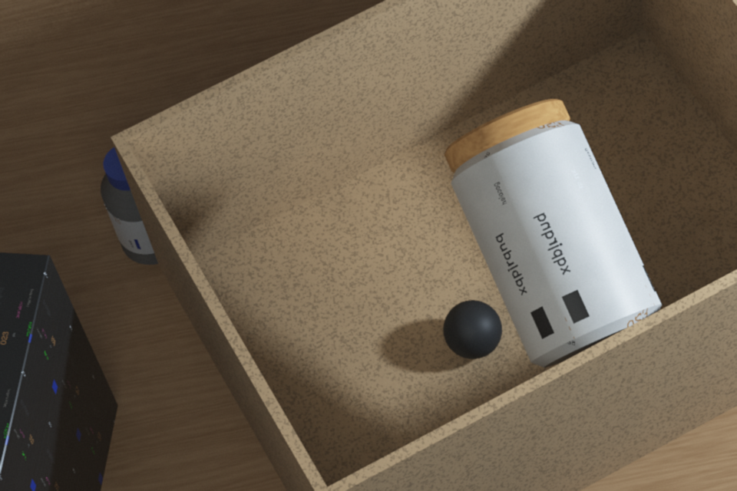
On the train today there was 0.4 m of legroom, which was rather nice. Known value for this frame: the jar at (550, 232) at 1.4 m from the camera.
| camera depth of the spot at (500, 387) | 1.58 m |
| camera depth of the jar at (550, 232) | 1.4 m |
